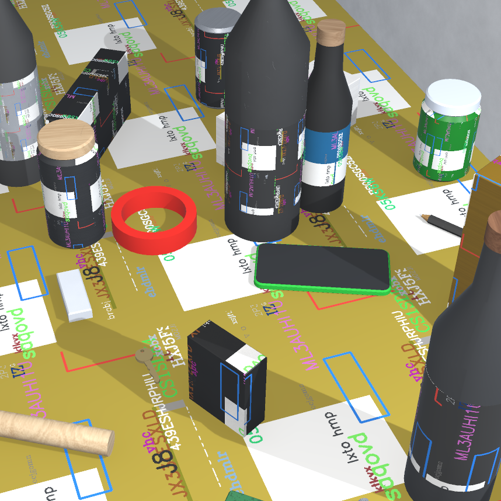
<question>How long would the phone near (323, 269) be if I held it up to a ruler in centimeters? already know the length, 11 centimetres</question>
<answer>11</answer>
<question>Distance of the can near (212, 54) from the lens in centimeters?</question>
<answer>99.3</answer>
